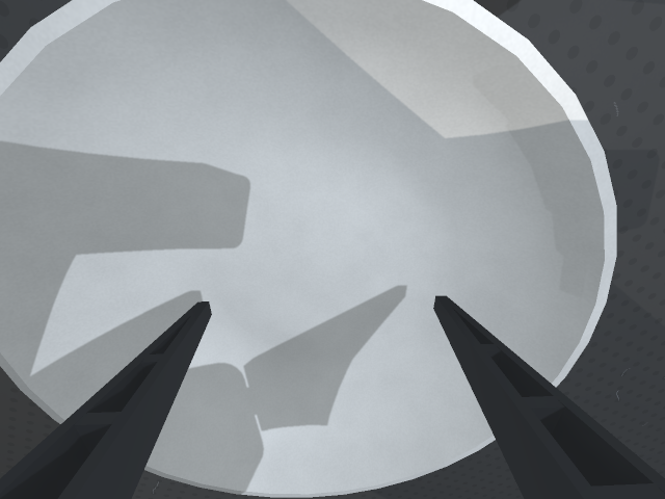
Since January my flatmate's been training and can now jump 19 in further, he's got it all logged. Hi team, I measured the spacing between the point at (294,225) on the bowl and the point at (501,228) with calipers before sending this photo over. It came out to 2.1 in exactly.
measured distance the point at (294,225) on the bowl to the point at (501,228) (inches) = 2.1
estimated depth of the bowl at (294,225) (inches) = 3.3
